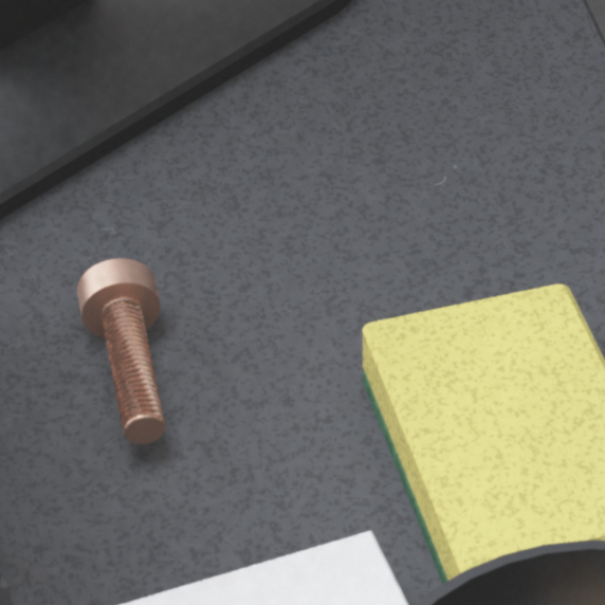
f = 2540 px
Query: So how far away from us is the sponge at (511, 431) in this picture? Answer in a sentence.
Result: The distance between the lens and the sponge at (511, 431) is 68.2 cm.
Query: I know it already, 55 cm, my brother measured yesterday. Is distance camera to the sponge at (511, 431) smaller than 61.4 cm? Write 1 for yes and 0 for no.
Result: 1
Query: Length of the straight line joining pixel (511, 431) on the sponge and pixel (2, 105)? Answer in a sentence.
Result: Measured in 3D, the distance from pixel (511, 431) on the sponge to pixel (2, 105) is 17.2 cm.
